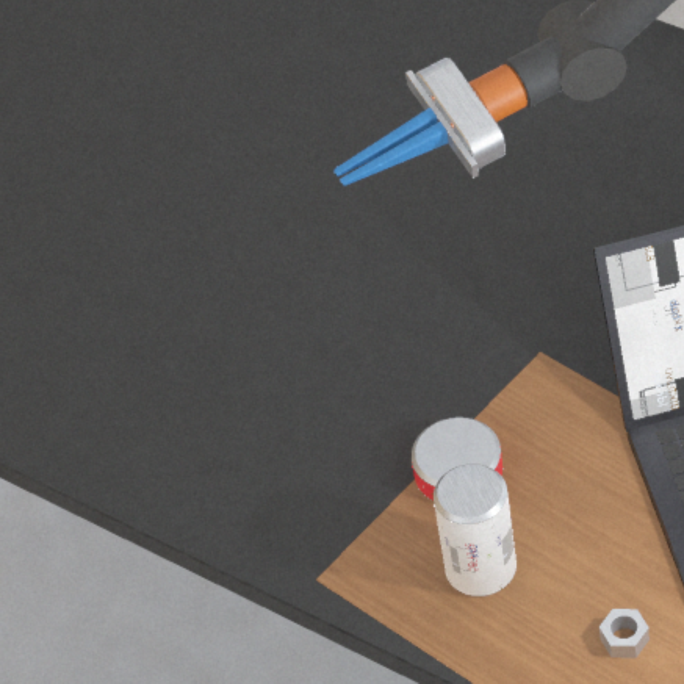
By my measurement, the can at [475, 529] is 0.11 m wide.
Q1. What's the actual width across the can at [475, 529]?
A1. 0.11 m

